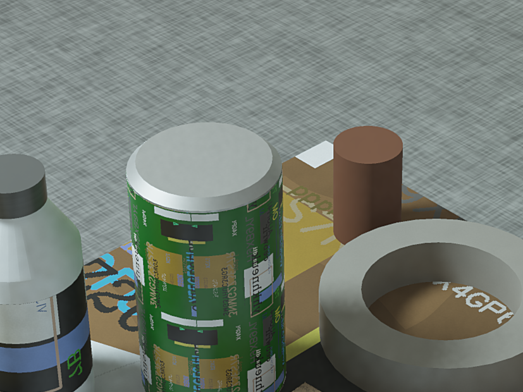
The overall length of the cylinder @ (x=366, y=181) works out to 5.3 cm.
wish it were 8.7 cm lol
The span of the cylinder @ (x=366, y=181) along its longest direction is 5.3 cm.
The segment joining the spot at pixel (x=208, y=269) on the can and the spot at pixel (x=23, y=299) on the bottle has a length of 8 cm.
